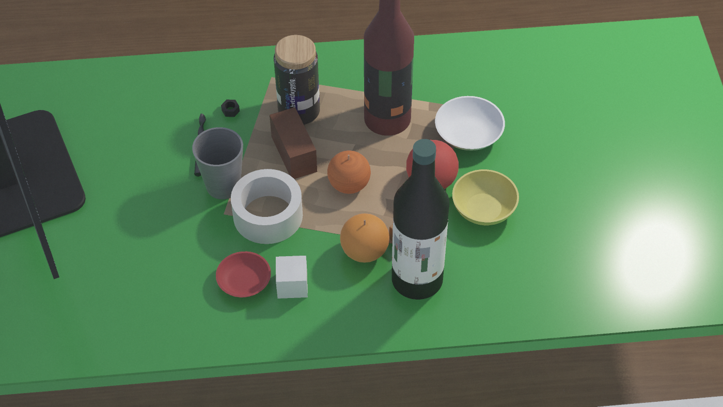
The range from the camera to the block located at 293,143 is 6.5 feet.
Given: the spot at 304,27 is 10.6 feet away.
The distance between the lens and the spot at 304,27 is 10.6 feet.
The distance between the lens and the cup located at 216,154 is 6.5 feet.
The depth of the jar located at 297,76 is 6.5 feet.
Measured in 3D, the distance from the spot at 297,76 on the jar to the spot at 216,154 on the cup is 0.6 feet.
